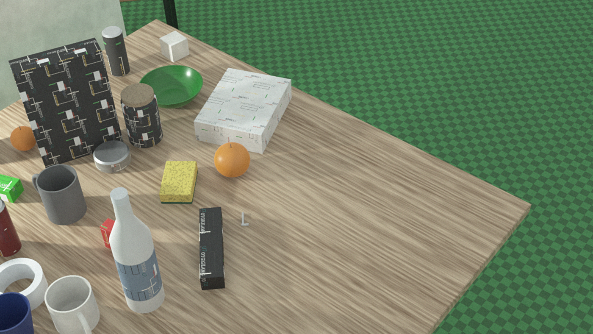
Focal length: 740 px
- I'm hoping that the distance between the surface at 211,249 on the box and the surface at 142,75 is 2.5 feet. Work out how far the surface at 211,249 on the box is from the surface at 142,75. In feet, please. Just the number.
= 2.3
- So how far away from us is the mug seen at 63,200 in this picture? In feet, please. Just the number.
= 5.2
